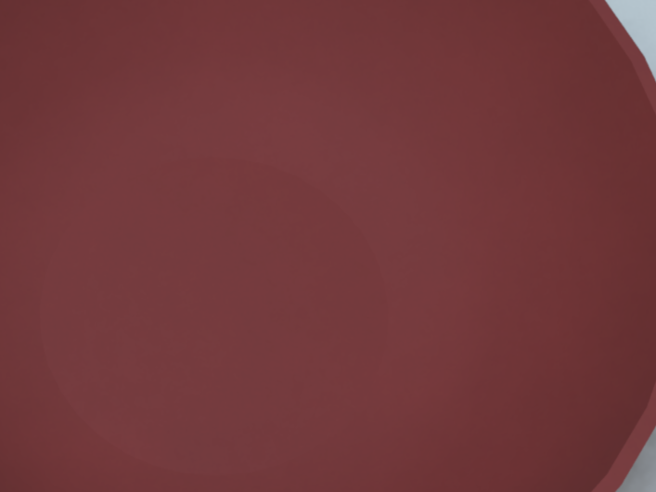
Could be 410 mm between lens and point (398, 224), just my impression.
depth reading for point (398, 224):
373 mm
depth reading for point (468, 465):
335 mm
